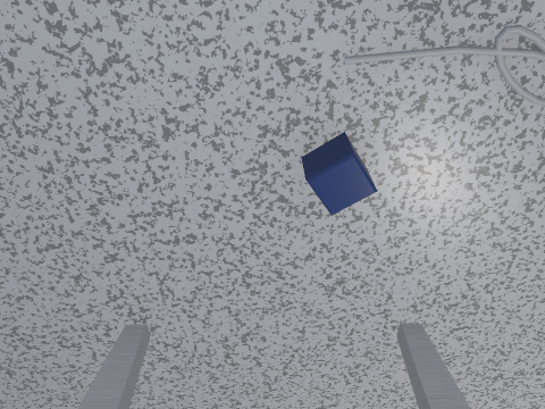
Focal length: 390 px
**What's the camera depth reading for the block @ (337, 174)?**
The distance between the lens and the block @ (337, 174) is 0.186 meters.

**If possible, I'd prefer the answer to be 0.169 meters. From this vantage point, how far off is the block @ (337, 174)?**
The depth of the block @ (337, 174) is 0.186 meters.

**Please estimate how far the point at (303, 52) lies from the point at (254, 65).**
From the point at (303, 52) to the point at (254, 65) it is 0.023 meters.

